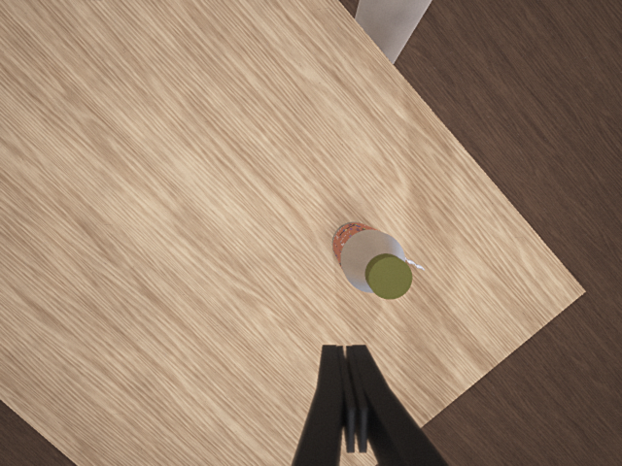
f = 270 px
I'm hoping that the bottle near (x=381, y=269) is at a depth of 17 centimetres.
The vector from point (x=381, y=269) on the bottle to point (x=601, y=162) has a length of 148 centimetres.
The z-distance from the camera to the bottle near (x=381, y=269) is 19 centimetres.
